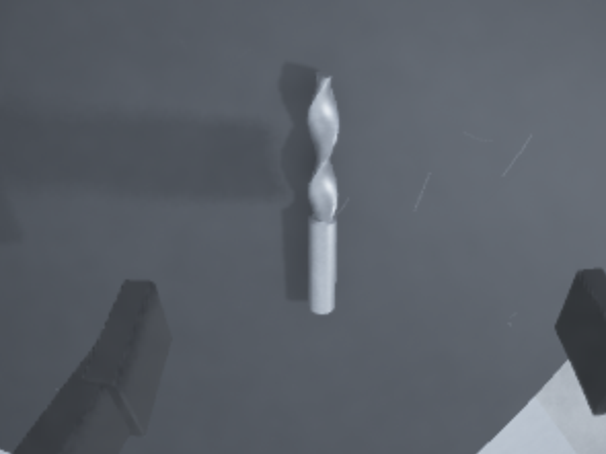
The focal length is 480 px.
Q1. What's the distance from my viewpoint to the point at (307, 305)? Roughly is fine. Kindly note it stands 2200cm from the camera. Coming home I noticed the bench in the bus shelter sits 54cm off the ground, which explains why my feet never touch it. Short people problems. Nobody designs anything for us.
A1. 2200cm can't be right. It looks like about 15cm.

